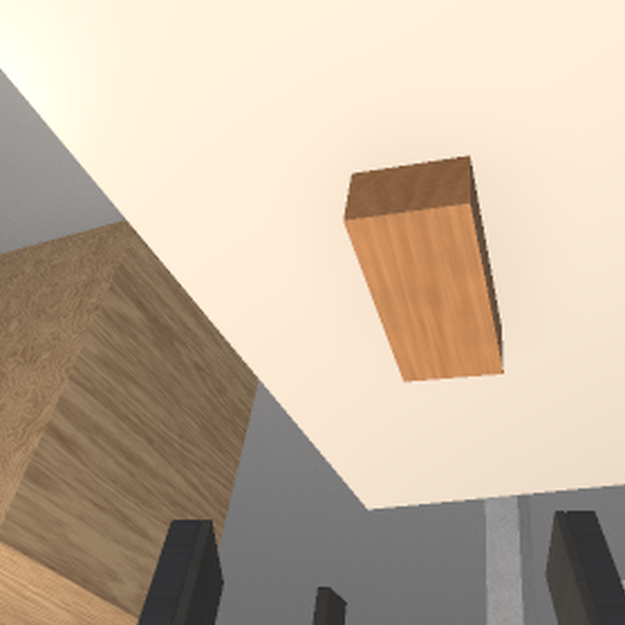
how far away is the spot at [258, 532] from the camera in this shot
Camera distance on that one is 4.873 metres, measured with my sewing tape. 4.873 metres
